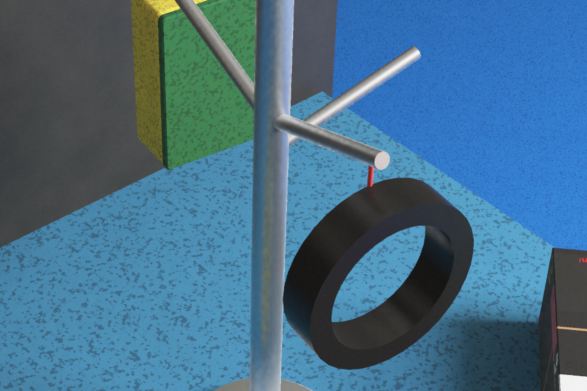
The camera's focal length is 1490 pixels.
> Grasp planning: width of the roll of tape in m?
0.099
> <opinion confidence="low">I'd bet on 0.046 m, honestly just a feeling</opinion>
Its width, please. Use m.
0.099
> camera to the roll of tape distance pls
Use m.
0.708
